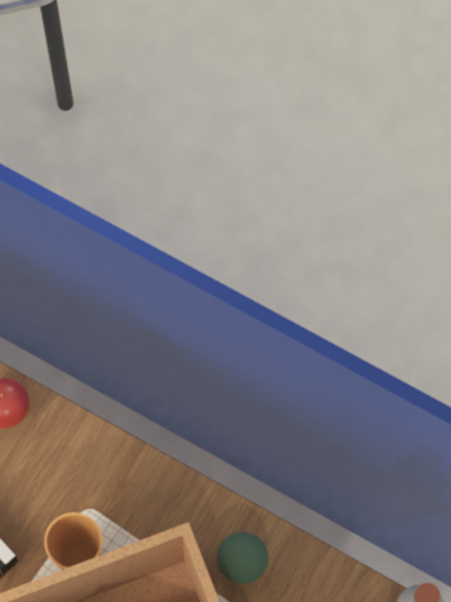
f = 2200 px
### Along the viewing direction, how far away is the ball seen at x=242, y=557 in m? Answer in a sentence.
I'd estimate 2.79 m.

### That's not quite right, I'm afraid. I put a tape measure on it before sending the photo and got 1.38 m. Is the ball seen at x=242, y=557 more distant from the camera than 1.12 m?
Yes

